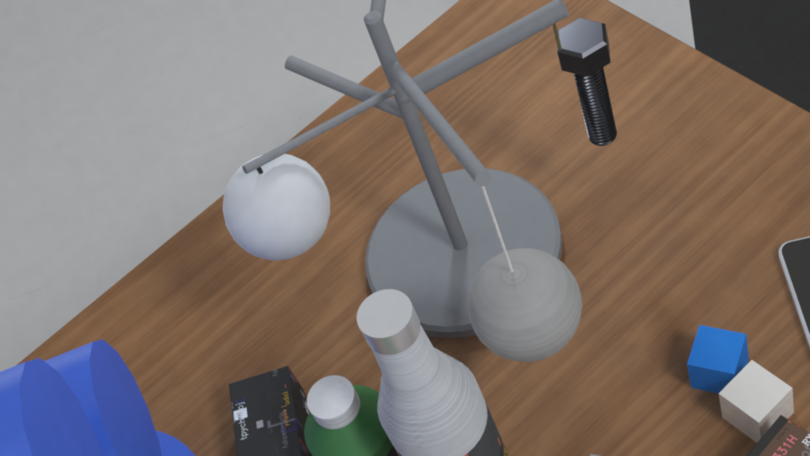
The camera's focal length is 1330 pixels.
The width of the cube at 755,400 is 3.6cm.
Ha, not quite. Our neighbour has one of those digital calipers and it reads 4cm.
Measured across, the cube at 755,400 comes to 4cm.
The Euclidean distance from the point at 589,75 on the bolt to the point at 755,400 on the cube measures 25.4cm.
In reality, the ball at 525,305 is 7.3cm wide.
